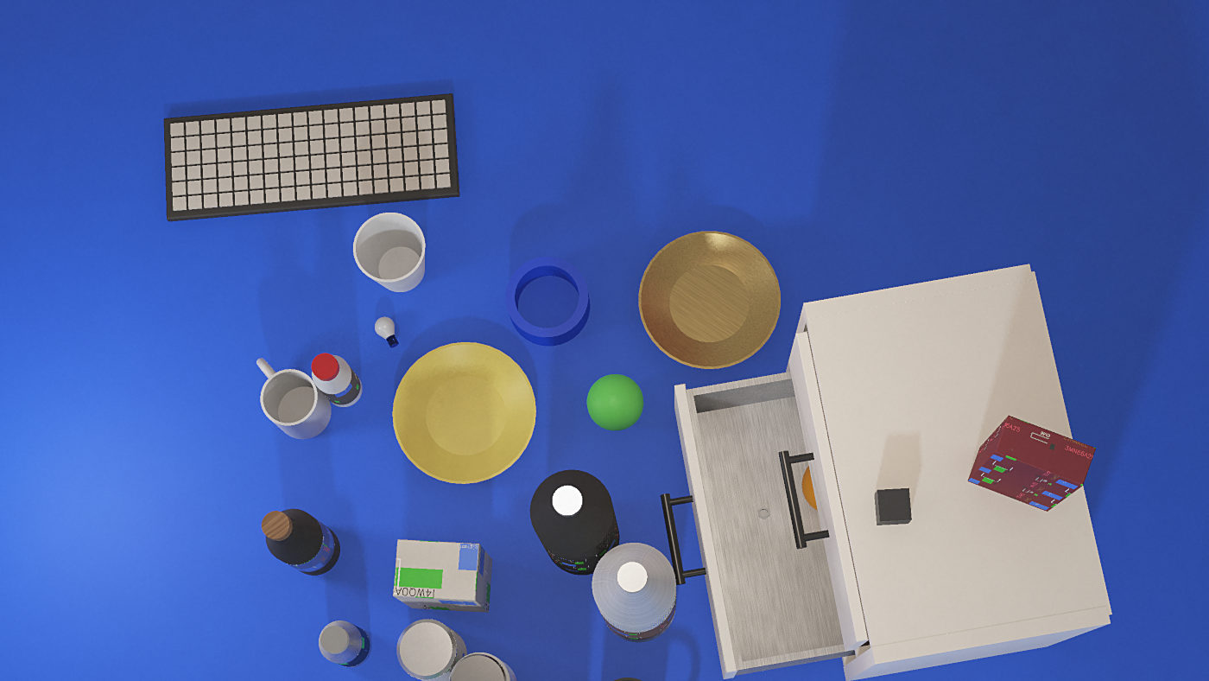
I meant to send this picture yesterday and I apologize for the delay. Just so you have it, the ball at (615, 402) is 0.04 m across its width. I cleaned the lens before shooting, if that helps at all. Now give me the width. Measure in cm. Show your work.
Actual span = 4.0 cm (from the question)
So the width is 4.0 cm.
